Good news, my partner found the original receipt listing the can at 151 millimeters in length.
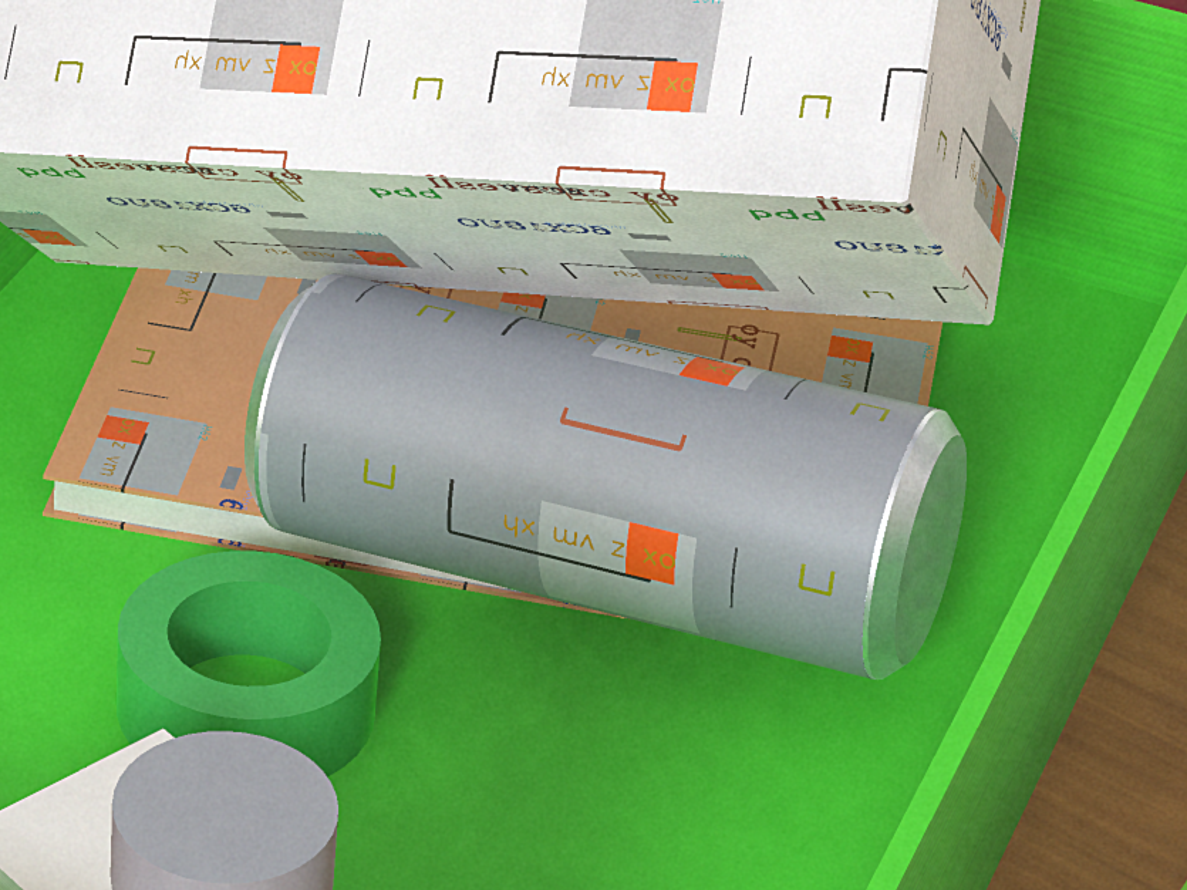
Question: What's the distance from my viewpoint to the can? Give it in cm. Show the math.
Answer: True size ≈ 15.1 cm (as stated)
Edges: (255, 381), (953, 556)
Apparent size = √((953 − 255)² + (556 − 381)²) = 720 px
Focal length ≈ 4040 px
Distance from the camera = focal length × true size ÷ apparent size = 4040 × 15.1 ÷ 720 = 84.7 cm
